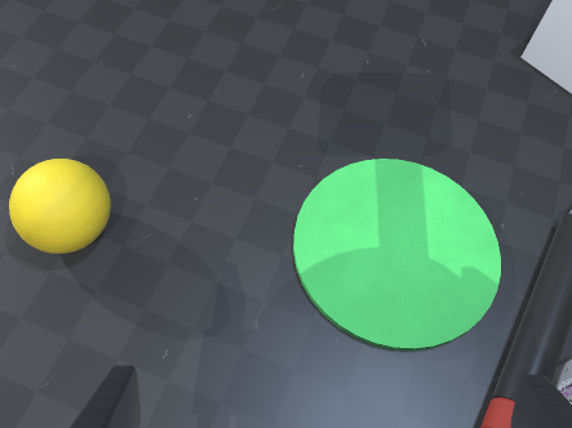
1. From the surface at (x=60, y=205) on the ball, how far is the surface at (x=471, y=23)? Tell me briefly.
About 0.251 m, straight-line.
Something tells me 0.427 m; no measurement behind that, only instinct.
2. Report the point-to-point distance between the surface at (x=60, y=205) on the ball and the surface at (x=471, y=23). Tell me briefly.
That's roughly 0.251 m.
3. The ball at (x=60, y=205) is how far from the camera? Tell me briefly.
That's 0.235 m.
